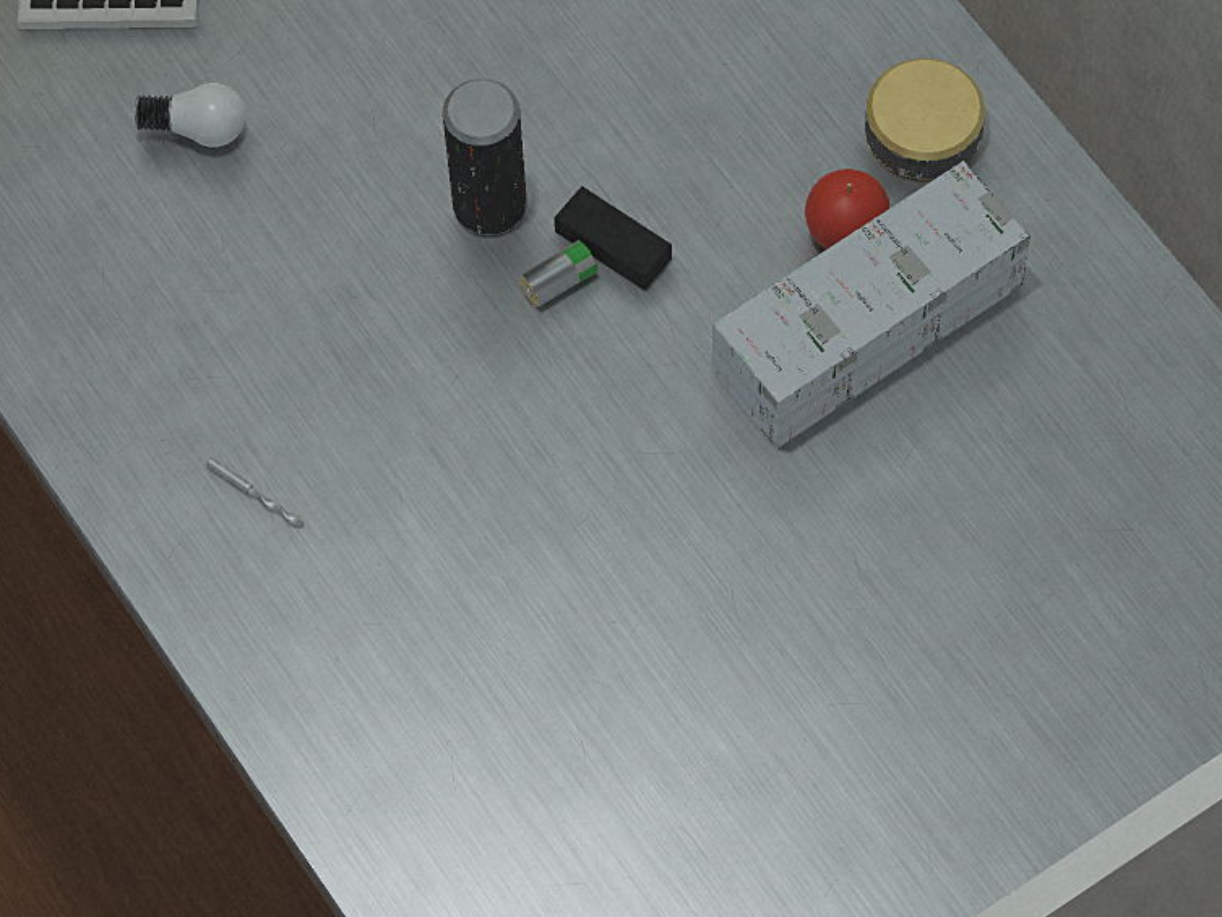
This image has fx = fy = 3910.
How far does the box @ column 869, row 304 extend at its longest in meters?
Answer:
0.23
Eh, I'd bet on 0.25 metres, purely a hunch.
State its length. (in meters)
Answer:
0.23
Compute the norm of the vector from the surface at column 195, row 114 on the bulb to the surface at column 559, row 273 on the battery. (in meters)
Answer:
0.29
